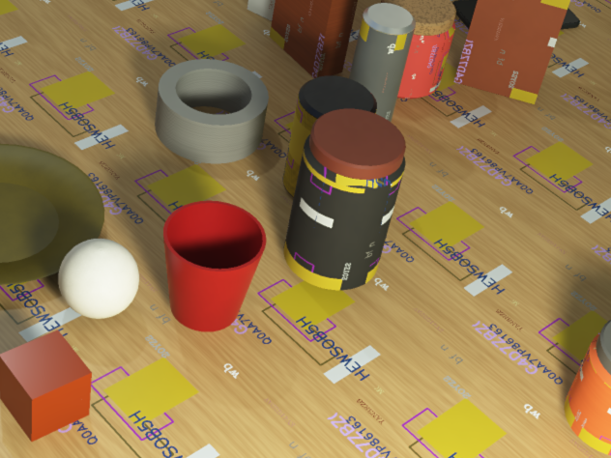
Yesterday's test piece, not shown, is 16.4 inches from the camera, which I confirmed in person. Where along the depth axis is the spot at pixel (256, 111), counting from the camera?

47.3 inches

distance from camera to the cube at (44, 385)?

35.8 inches

